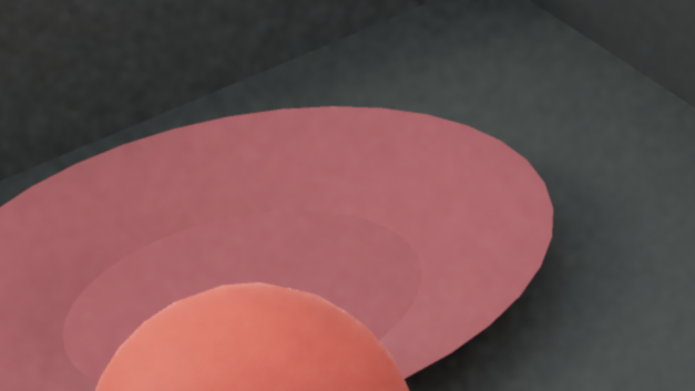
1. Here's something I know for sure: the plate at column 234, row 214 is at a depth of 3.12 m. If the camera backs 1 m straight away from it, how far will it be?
That would be 4.12 m.
